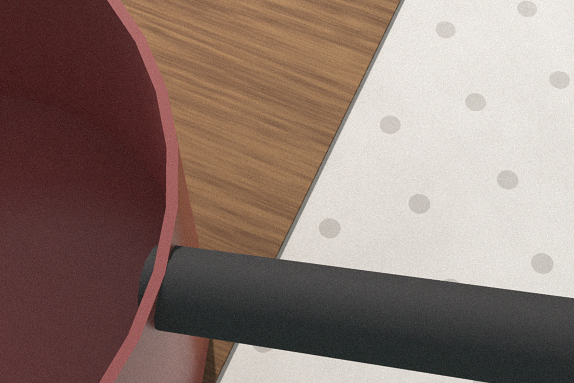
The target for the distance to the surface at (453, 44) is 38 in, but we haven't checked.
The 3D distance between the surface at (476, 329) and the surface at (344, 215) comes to 6 in.
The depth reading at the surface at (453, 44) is 16 in.
